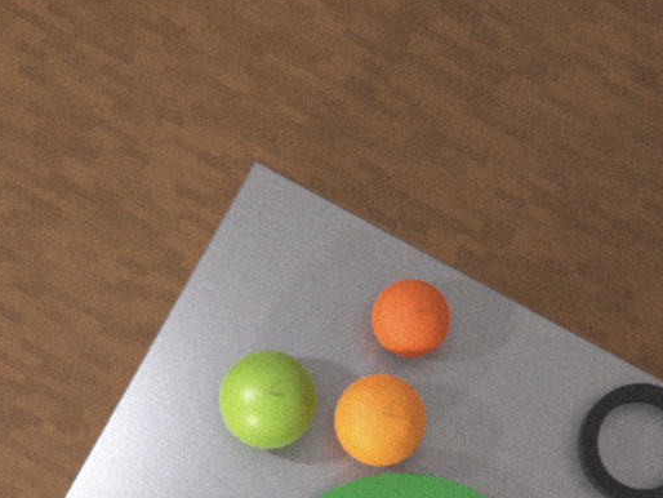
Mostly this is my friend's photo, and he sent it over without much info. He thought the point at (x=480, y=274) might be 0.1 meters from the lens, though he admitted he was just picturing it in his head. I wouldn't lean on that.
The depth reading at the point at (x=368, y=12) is 2.74 meters.
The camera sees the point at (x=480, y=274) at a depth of 2.68 meters.
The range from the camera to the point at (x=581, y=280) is 2.68 meters.
